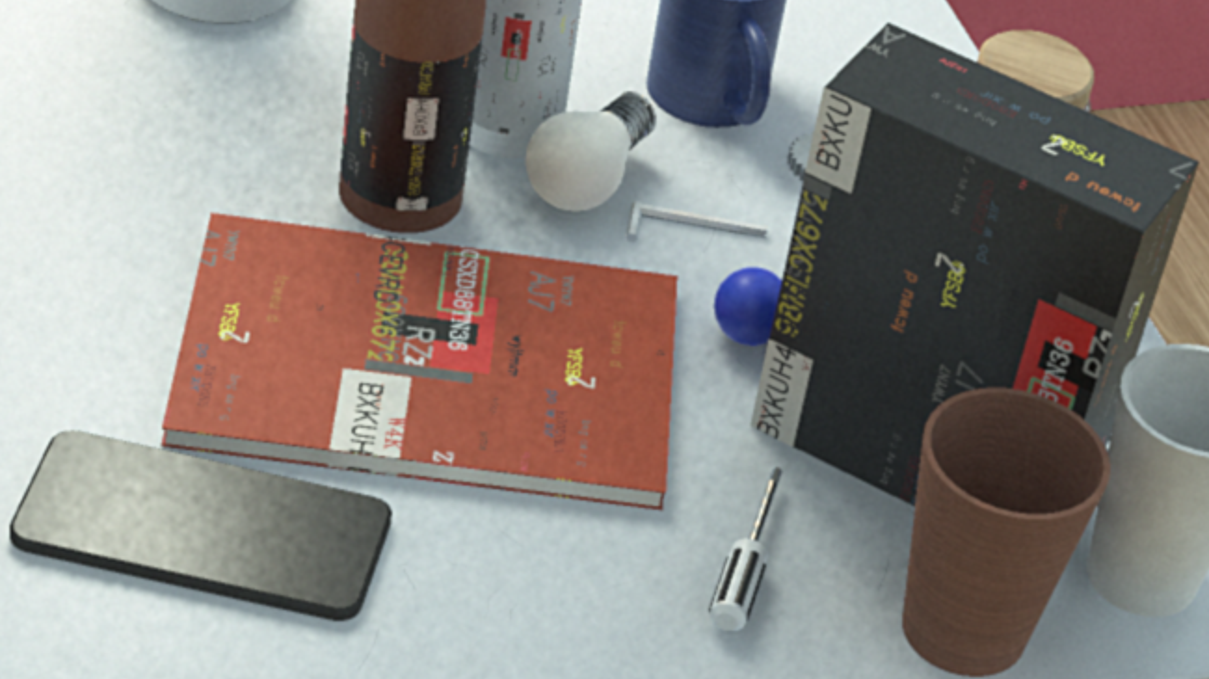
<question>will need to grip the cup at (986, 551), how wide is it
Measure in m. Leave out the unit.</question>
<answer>0.07</answer>
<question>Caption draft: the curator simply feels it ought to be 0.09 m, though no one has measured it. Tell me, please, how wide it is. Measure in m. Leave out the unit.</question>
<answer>0.07</answer>
